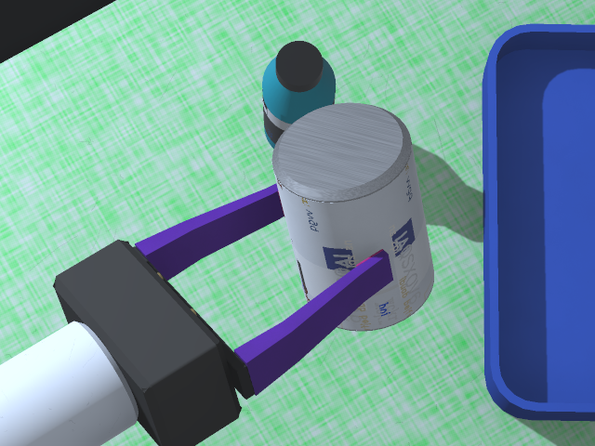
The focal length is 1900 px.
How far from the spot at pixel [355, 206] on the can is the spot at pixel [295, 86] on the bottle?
235 millimeters.

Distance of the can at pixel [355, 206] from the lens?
972 millimeters.

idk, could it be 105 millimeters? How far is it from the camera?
972 millimeters.

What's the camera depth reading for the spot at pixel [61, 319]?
1287 millimeters.

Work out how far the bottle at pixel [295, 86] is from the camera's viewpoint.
1192 millimeters.

